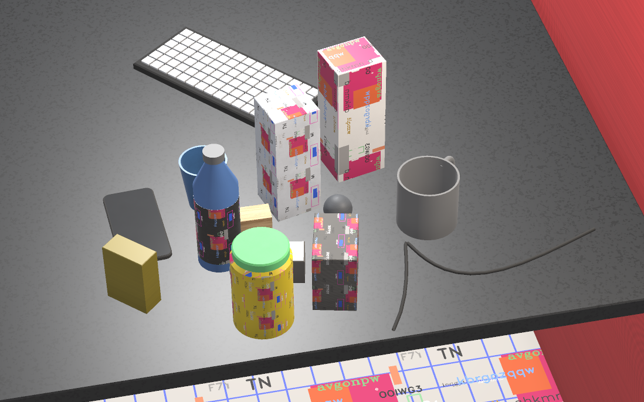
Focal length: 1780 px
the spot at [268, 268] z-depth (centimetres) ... 234
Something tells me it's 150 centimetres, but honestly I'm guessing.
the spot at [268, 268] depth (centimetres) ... 234
